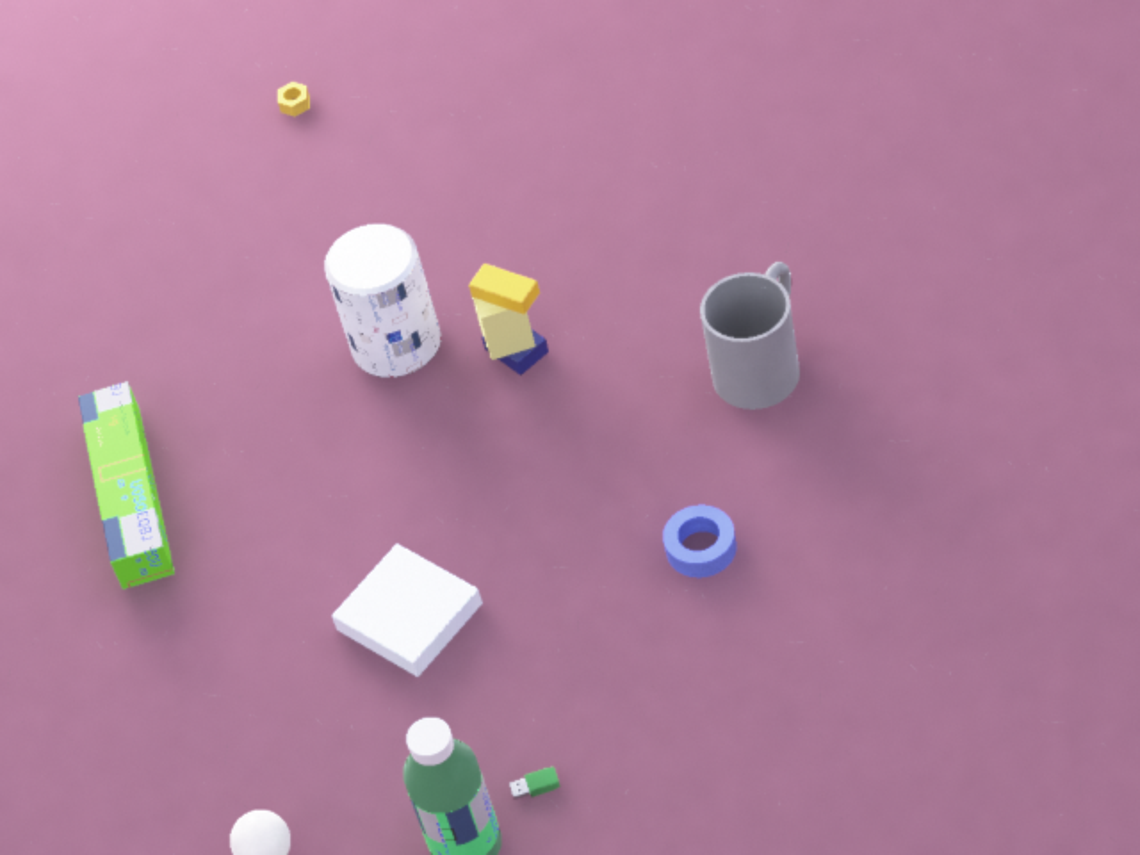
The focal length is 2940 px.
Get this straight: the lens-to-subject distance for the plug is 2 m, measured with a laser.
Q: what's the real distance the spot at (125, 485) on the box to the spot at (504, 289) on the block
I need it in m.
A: 0.3
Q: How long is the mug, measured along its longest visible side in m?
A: 0.1
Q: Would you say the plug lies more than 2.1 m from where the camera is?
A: No
